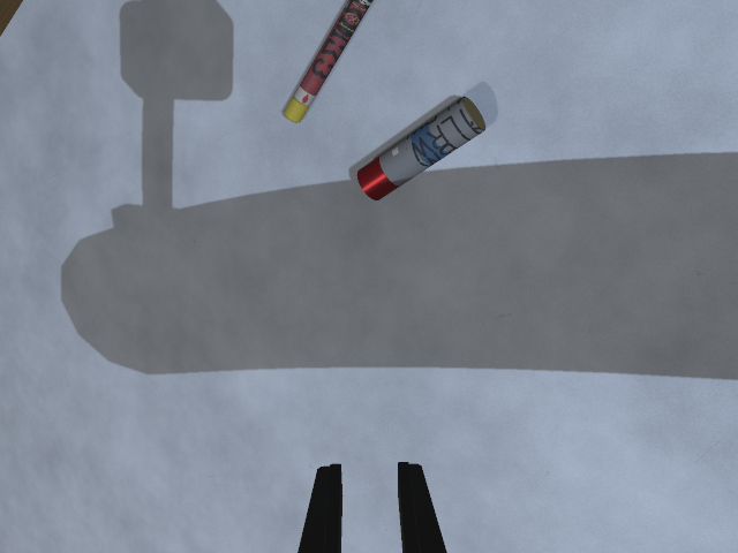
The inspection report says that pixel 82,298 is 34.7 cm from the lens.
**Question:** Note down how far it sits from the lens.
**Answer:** Seen from the camera, pixel 82,298 lies at a depth of 34.7 cm.

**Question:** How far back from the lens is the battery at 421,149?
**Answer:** Seen from the camera, the battery at 421,149 lies at a depth of 22.1 cm.

